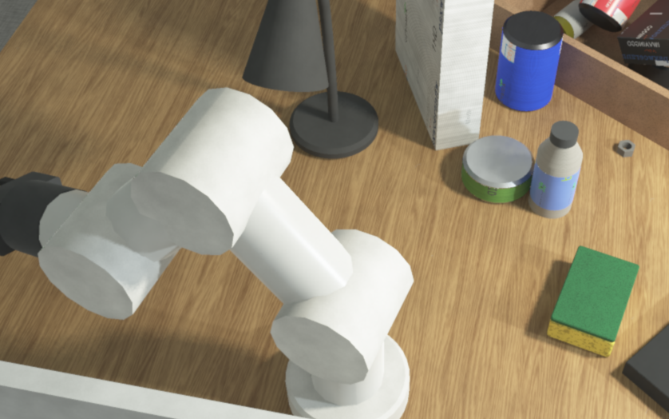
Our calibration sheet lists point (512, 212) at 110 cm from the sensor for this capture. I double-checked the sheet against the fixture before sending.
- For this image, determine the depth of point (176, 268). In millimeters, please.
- ~1067 millimeters.
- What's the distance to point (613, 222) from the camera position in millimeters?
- ~1084 millimeters.
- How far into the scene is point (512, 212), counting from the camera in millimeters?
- 1100 millimeters.
